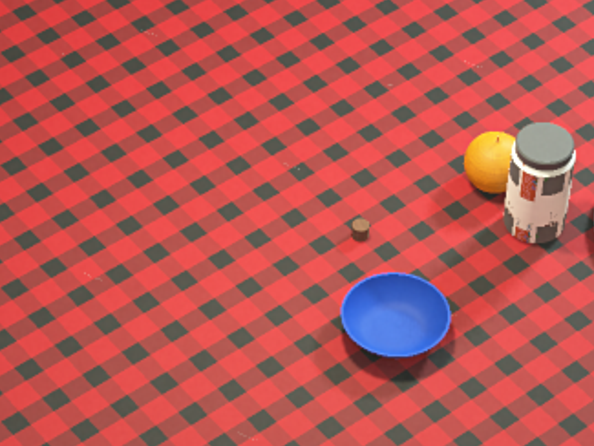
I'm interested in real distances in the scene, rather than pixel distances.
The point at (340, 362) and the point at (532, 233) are 30 centimeters apart.
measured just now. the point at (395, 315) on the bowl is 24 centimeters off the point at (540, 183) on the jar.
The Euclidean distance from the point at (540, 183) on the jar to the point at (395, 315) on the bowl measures 24 centimeters.
